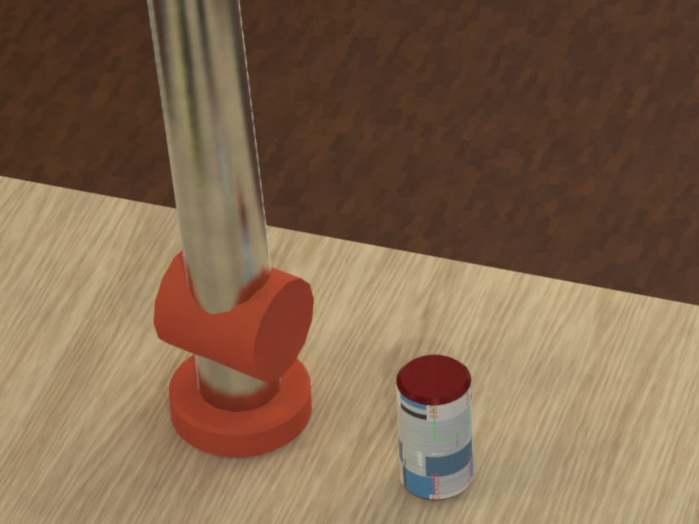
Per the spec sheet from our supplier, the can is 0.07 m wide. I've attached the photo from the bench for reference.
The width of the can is 0.07 m.
